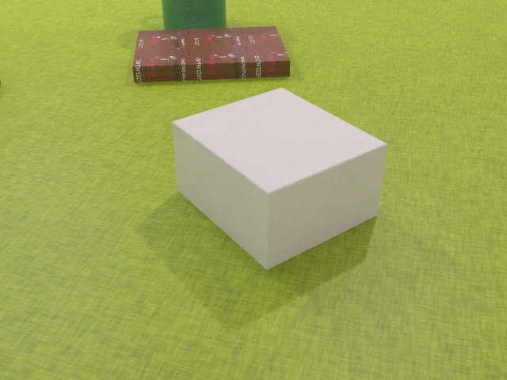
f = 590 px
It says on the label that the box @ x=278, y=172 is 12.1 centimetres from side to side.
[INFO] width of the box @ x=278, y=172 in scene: 12.1 centimetres
